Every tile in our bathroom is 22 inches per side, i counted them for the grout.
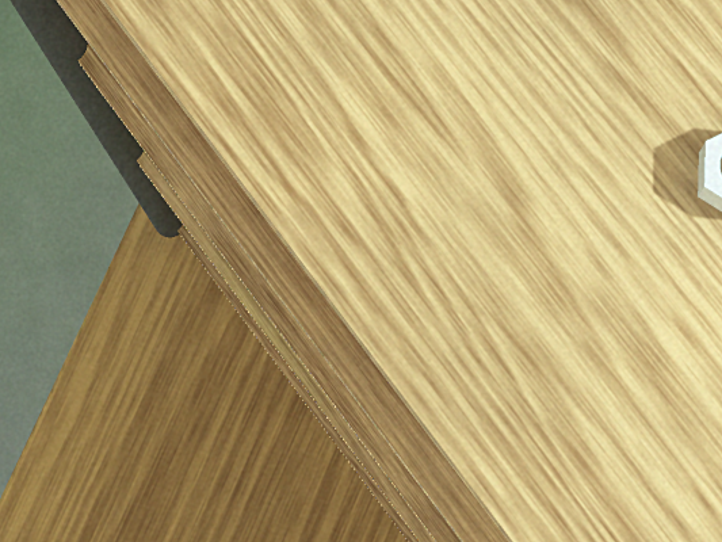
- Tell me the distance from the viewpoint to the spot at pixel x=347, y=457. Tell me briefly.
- 35.6 inches.
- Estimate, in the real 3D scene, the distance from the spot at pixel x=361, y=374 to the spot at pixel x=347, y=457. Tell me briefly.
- Close to 16.8 inches.
